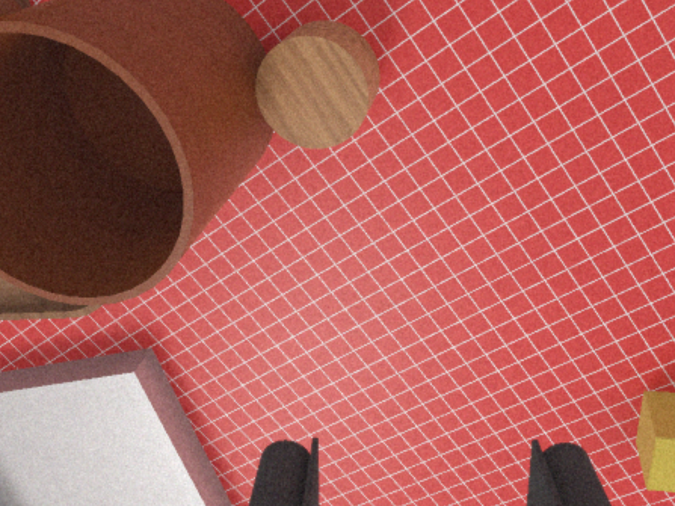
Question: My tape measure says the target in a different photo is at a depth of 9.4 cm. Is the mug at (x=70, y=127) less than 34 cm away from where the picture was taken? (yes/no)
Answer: Yes.

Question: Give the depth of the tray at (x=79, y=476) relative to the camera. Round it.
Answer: 41 cm.

